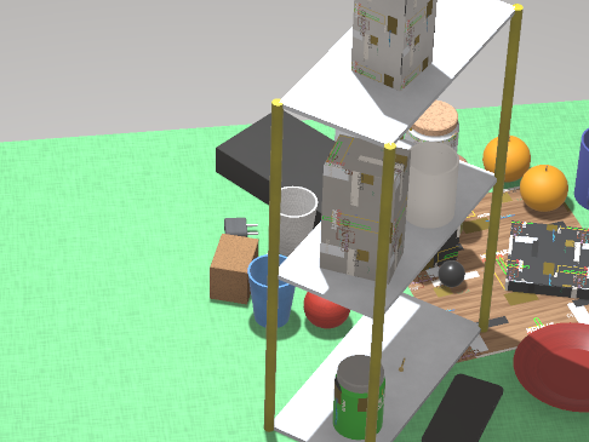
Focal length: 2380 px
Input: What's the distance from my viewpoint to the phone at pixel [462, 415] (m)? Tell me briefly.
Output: Depth: 3.31m.
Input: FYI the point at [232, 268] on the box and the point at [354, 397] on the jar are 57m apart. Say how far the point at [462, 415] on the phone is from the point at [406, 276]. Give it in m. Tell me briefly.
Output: approx 0.3m
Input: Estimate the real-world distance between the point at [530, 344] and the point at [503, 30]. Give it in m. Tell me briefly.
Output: 2m
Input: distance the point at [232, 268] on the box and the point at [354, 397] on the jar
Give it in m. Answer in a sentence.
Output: Roughly 0.34m. The 57m figure must have the wrong number or unit.
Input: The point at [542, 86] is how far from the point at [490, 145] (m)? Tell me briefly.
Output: roughly 1.51m
